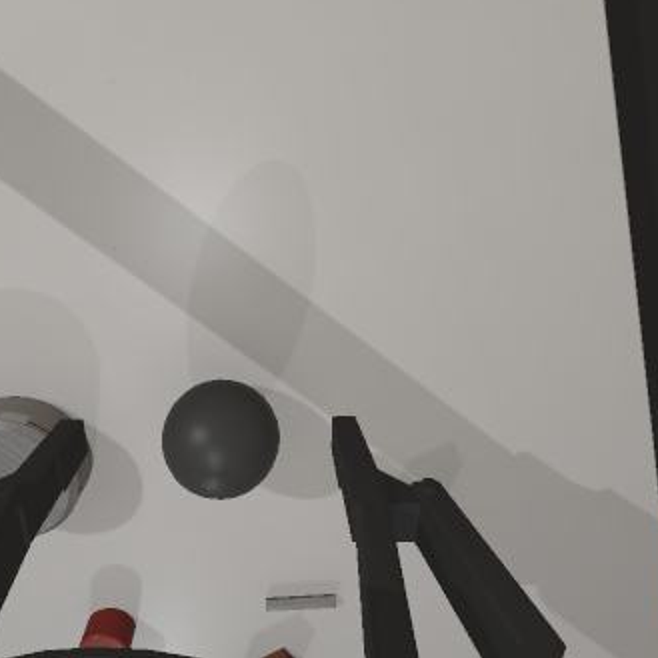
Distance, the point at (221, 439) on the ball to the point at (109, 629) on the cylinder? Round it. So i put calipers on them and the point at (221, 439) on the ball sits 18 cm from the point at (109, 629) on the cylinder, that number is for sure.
18 cm, going by the figure you gave.

